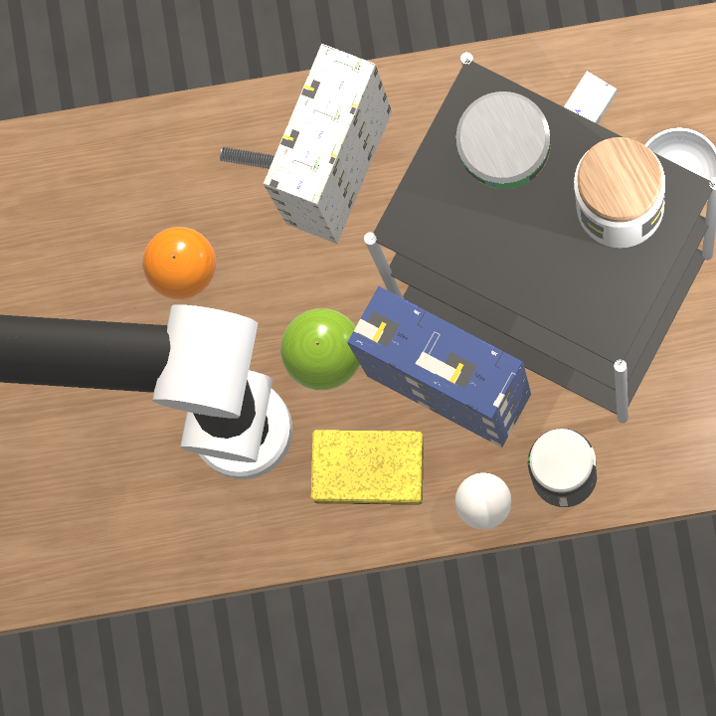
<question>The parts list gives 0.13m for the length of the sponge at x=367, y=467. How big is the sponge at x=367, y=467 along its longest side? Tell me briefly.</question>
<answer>Along its longest axis, the sponge at x=367, y=467 measures 0.13m.</answer>
